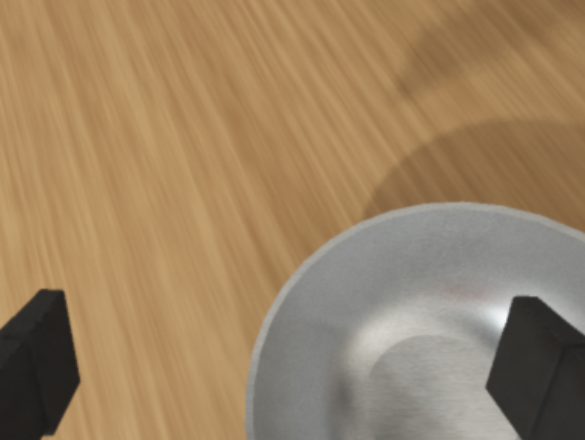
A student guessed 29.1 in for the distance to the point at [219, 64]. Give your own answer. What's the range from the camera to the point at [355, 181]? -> 9.5 in.
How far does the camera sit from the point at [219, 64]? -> 11 in.
